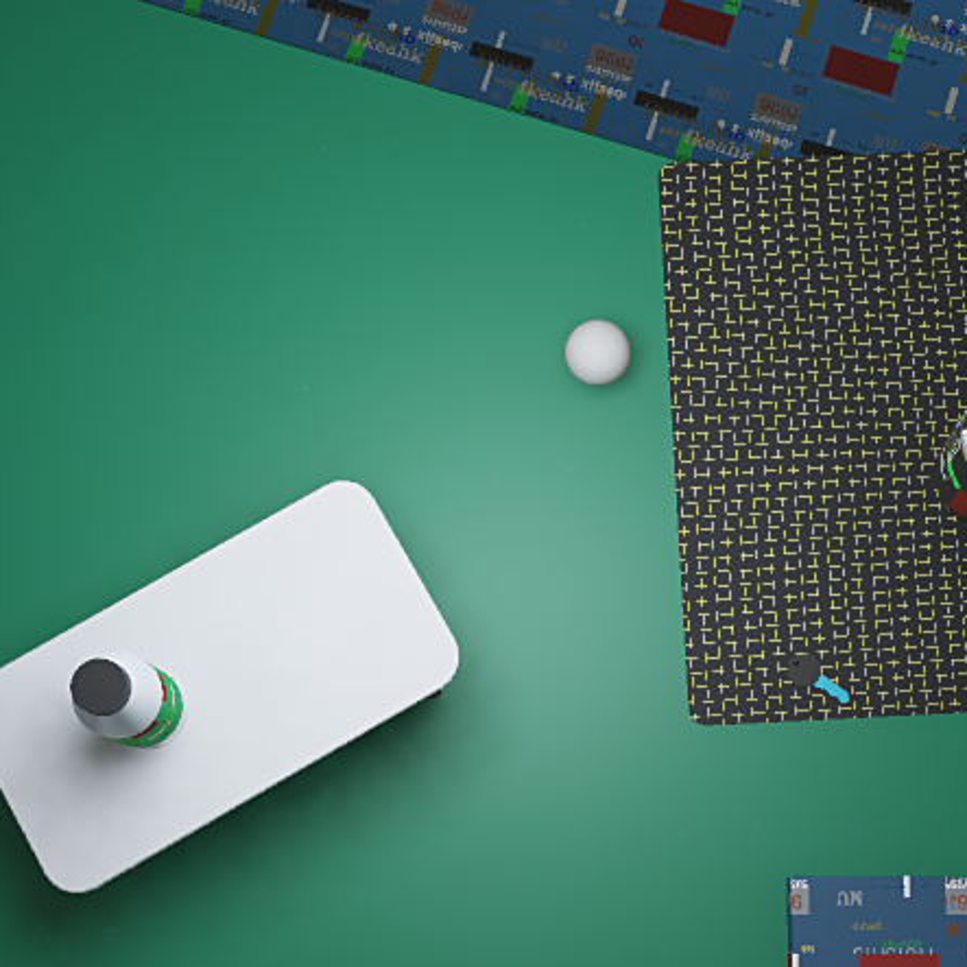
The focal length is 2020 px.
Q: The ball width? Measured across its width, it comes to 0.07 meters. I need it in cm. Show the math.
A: Physical size ≈ 7.0 cm, as given
No estimate is needed, so the answer is 7.0 cm.
